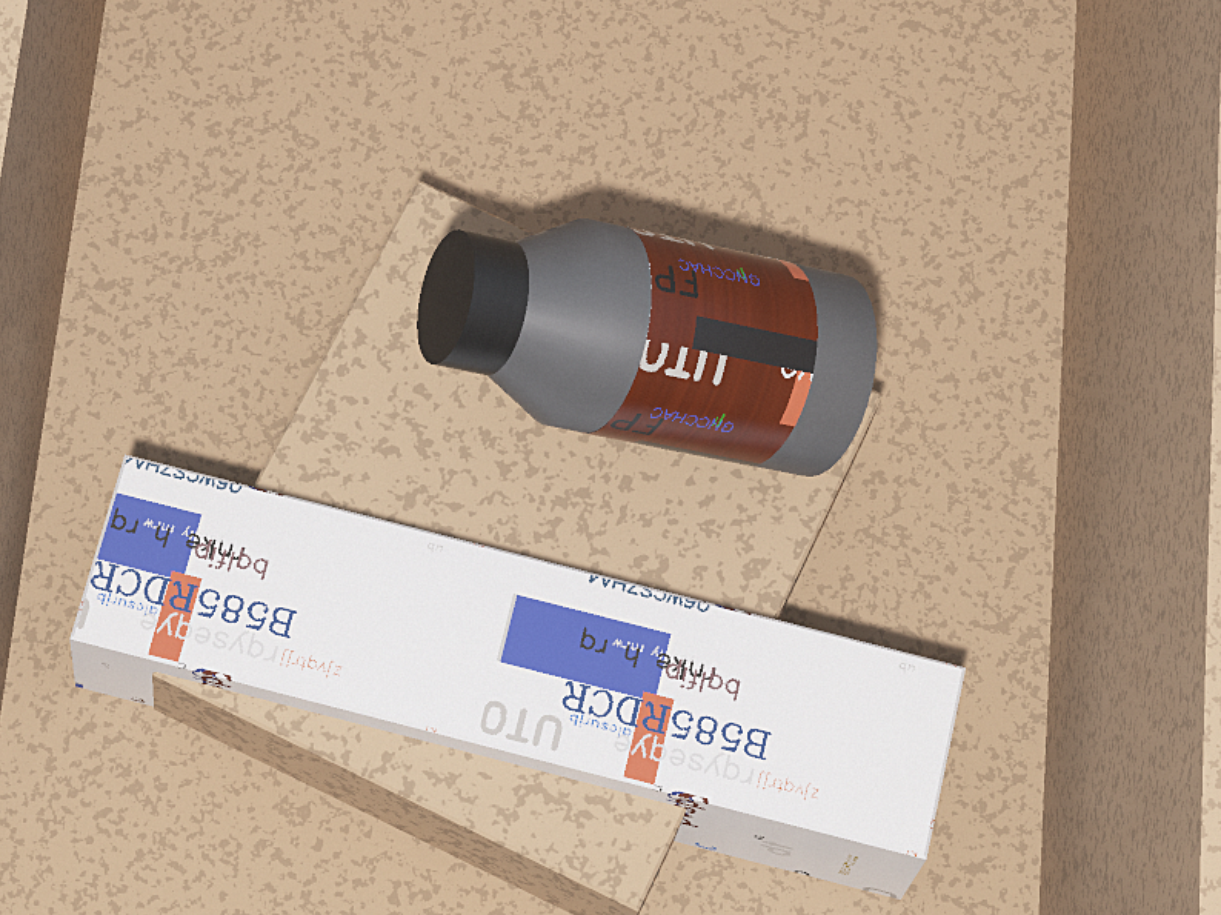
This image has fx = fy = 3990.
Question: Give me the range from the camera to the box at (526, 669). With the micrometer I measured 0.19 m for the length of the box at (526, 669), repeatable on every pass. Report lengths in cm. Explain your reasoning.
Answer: Physical size ≈ 19.0 cm (from the question)
Opposite edges: (91, 566), (940, 785)
Size in the image = sqrt((940 - 91)^2 + (785 - 566)^2) = 877 px
Depth = focal length * physical size / size in the image = 3990 * 19.0 / 877 = 86.4 cm
